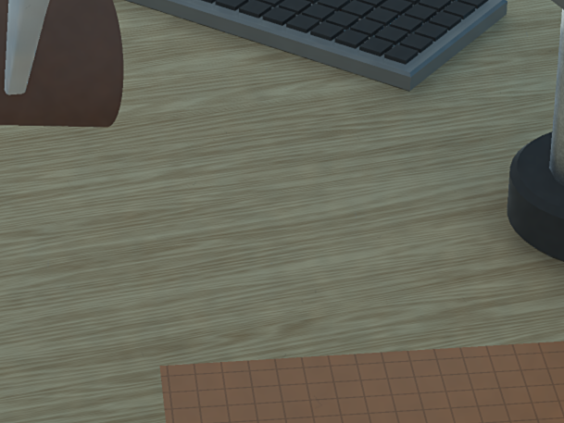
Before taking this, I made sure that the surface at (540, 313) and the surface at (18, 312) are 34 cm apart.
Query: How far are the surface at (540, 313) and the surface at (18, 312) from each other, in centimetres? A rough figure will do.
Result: 34 cm
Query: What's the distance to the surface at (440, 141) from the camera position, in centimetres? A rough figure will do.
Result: 167 cm
